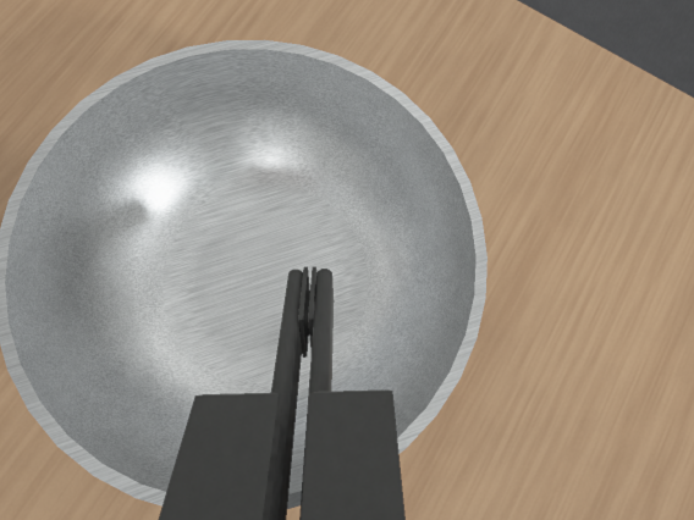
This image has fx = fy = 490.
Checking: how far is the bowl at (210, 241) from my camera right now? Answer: Roughly 0.165 meters.
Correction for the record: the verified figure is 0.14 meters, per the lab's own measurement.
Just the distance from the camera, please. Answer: 0.14 meters.
